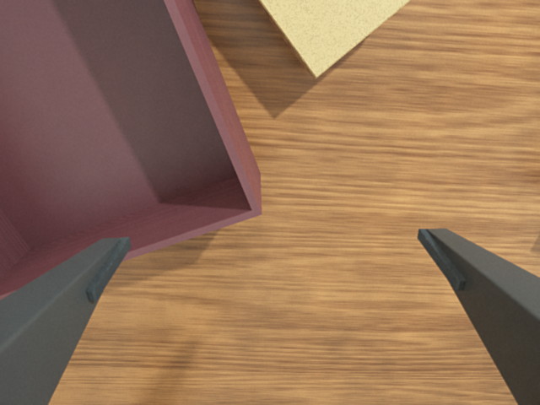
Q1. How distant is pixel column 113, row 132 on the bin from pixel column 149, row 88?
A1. About 1.6 in.

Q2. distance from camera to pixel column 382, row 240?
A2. About 12.2 in.

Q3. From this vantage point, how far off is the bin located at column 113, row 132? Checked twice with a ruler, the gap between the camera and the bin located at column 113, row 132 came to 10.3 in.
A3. 10.3 in.

